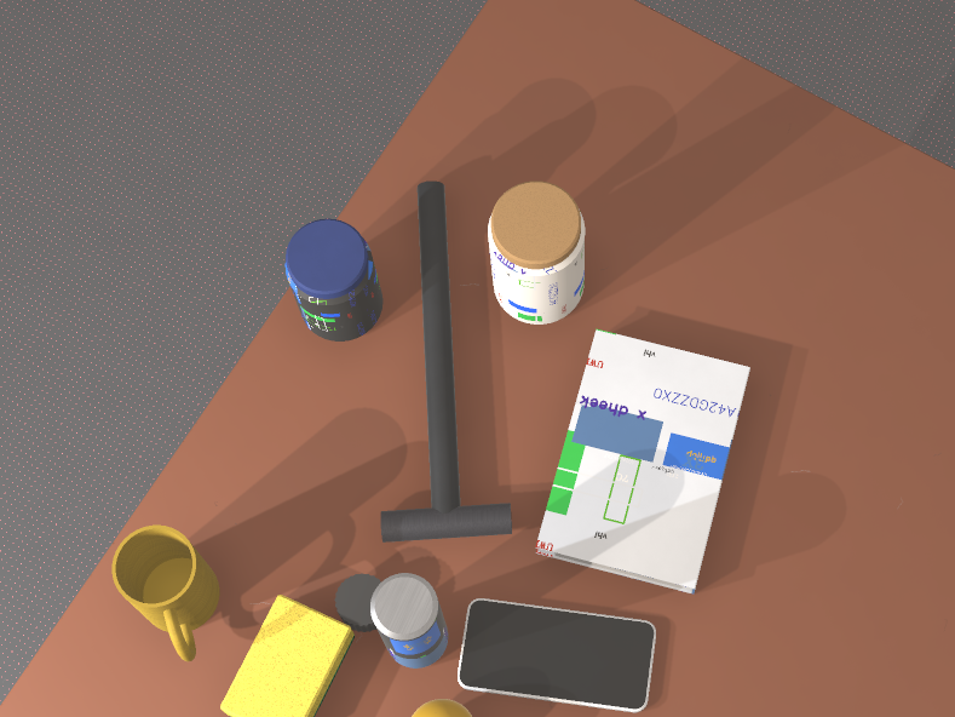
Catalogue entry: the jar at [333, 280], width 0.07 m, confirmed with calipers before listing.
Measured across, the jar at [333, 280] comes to 0.07 m.
